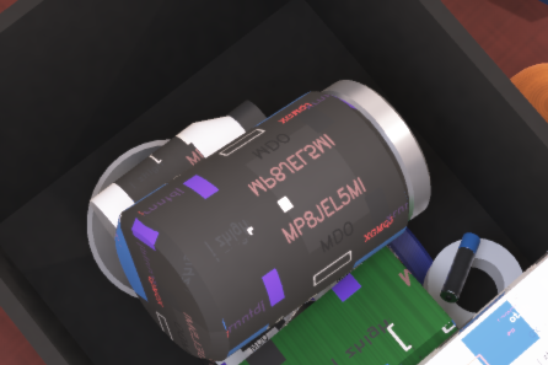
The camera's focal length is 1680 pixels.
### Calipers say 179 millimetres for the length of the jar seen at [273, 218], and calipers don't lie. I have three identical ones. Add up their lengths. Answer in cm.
53.7 cm

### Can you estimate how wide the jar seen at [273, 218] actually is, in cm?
9.6 cm

